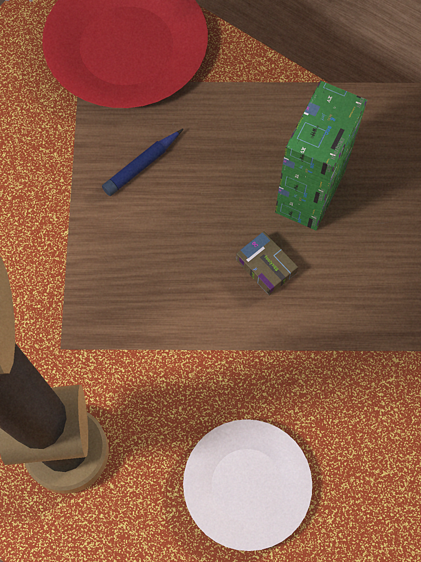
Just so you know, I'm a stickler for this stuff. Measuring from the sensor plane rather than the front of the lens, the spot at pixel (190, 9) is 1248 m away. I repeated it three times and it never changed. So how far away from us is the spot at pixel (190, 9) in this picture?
1248 m can't be right. It looks like about 1248mm.
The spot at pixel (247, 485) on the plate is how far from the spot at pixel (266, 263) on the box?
275mm
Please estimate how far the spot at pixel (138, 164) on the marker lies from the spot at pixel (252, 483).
438mm
